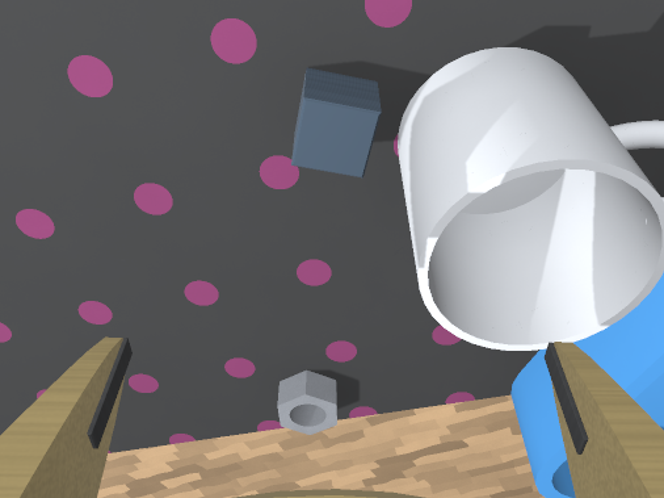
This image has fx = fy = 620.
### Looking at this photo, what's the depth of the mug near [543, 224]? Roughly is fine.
25 cm

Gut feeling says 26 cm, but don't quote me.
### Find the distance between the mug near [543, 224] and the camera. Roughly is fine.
25 cm

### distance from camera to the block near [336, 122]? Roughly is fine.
22 cm

